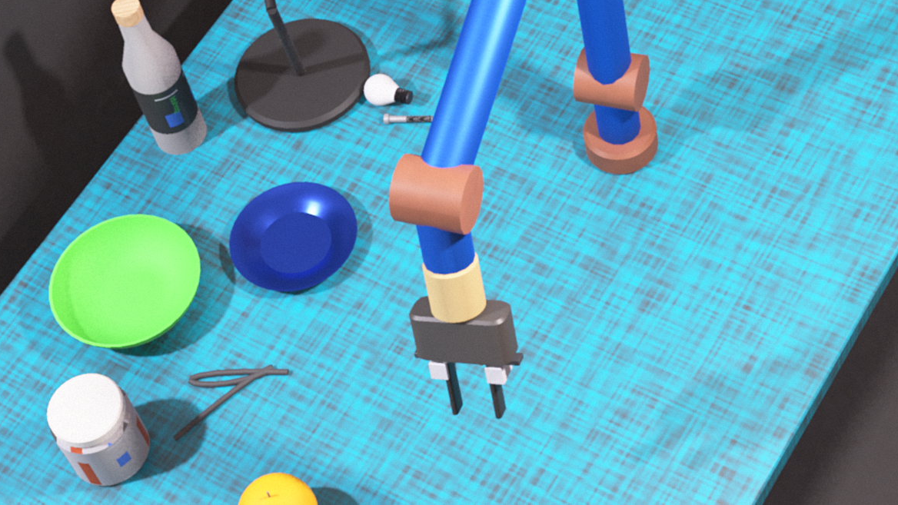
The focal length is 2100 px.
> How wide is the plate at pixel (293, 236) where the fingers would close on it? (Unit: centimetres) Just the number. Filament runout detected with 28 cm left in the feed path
14
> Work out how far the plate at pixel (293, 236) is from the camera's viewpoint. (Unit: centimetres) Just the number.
231
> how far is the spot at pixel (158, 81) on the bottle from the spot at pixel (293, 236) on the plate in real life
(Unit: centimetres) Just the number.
22
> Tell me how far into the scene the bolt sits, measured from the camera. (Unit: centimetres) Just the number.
236
